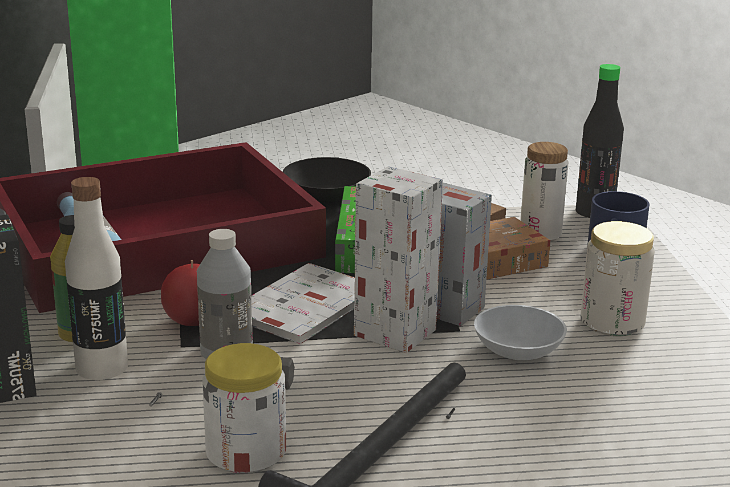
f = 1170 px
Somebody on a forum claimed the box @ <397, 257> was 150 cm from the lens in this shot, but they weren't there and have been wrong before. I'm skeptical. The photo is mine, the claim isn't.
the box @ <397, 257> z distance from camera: 135 cm
